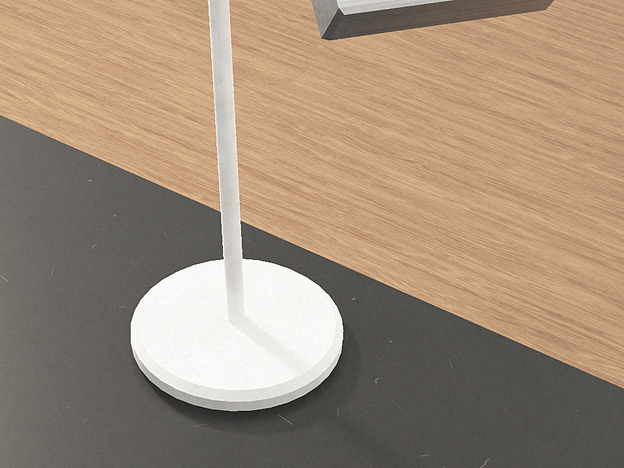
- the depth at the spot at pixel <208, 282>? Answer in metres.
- Approx. 0.92 metres
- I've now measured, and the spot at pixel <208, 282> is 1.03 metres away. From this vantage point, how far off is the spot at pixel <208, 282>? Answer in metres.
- 1.03 metres
